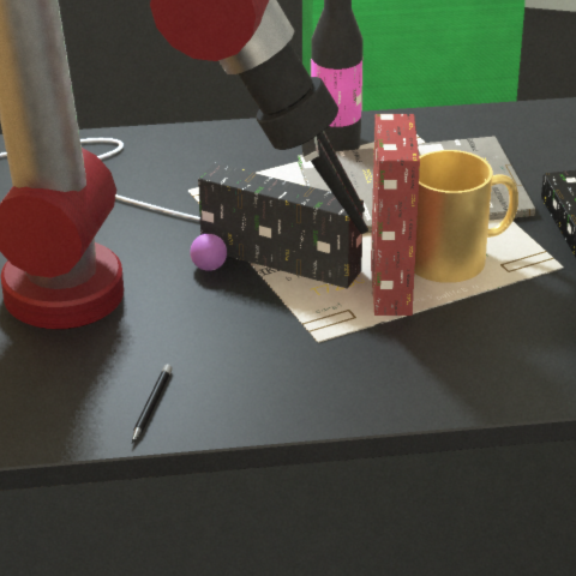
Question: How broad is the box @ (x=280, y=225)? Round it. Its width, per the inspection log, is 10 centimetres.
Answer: 10 centimetres

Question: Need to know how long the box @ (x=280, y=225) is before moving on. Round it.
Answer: 19 centimetres

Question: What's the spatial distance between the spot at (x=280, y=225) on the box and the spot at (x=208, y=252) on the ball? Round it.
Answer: 8 centimetres

